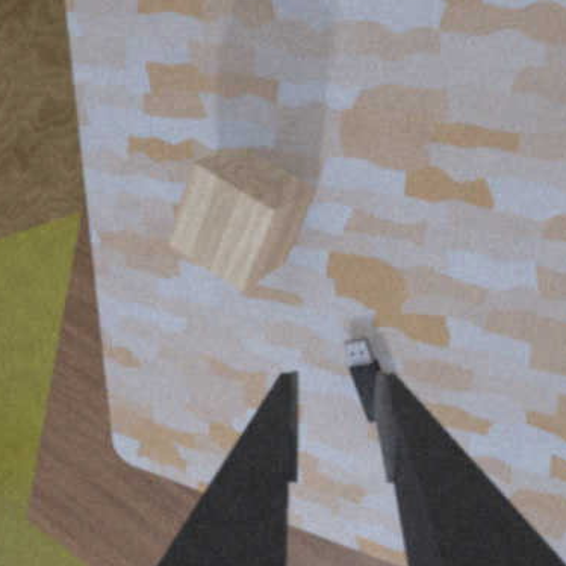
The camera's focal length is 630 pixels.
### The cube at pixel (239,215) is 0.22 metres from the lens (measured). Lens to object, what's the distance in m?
0.22

